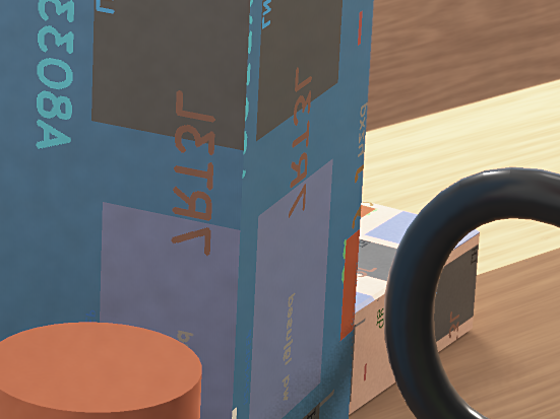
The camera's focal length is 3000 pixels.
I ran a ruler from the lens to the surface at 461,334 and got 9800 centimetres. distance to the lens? 9800 centimetres can't be right. It looks like about 70.6 centimetres.
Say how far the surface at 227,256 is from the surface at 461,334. 21.7 centimetres
